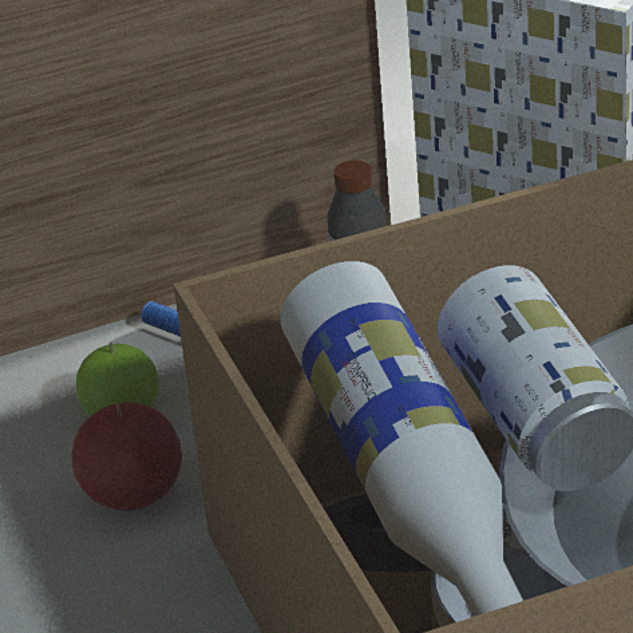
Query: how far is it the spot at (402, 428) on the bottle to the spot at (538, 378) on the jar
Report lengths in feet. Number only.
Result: 0.3
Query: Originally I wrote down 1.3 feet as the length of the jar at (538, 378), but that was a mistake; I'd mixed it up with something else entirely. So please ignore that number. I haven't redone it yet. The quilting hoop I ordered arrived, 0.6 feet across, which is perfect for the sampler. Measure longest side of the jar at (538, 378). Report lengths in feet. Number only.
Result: 0.5
